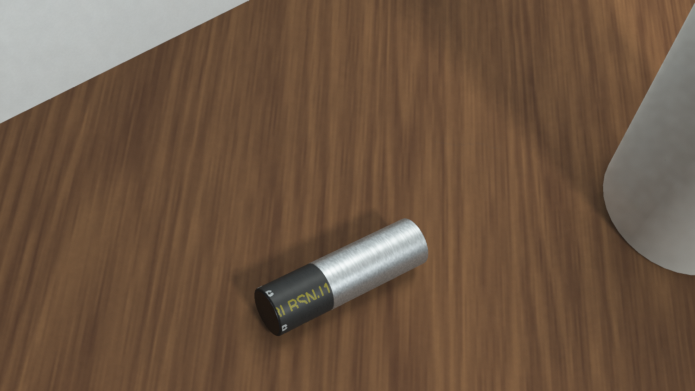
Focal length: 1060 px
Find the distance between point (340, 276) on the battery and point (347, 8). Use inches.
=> about 4.4 inches
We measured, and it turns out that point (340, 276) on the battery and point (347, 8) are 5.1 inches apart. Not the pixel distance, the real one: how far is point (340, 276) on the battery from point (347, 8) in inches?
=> 5.1 inches
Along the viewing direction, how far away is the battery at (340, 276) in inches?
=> about 13.2 inches
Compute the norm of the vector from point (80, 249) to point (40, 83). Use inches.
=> about 2.4 inches
